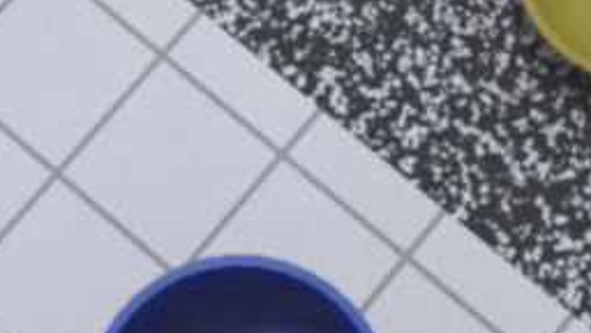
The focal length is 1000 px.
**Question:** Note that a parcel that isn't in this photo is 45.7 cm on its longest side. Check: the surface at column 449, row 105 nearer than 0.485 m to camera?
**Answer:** yep

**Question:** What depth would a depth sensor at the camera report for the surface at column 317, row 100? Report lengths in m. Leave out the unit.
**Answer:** 0.358

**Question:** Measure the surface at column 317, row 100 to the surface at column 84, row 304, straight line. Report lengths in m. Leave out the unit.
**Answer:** 0.108

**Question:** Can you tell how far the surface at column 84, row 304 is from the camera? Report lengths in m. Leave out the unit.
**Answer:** 0.343

